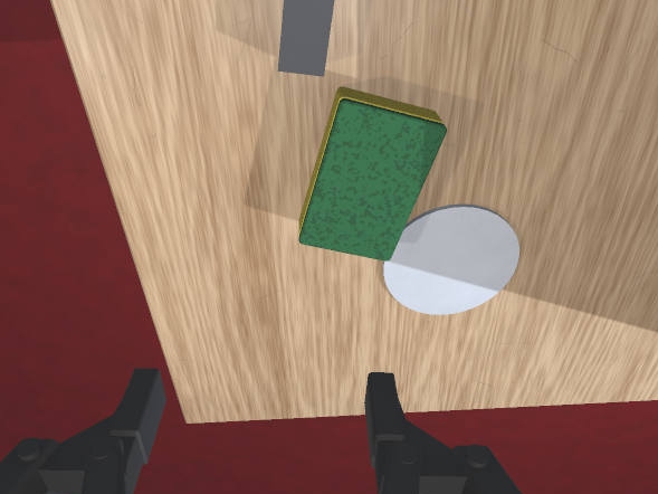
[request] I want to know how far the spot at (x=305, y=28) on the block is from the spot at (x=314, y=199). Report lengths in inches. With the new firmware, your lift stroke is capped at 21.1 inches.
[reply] In the real scene, the spot at (x=305, y=28) on the block and the spot at (x=314, y=199) are separated by 3.8 inches, point to point.
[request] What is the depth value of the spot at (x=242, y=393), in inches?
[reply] The scene depth at the spot at (x=242, y=393) is 17.5 inches.
